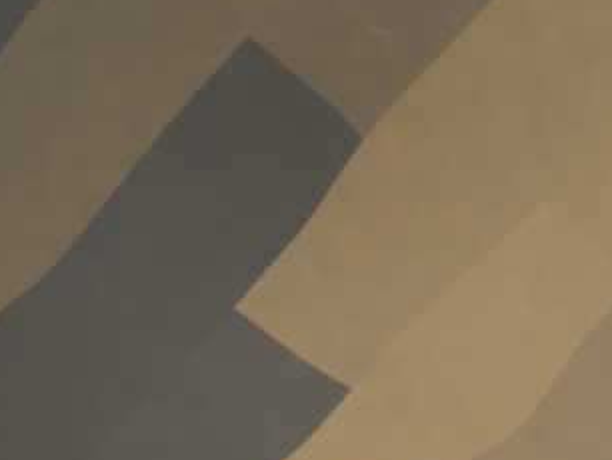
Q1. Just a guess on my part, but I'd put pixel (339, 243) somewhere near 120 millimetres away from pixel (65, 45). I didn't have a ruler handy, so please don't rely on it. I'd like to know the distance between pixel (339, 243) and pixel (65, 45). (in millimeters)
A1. 60

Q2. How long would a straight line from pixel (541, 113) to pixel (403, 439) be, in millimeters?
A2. 70

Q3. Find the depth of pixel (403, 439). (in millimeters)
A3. 164

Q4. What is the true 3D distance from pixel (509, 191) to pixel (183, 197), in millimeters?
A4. 60

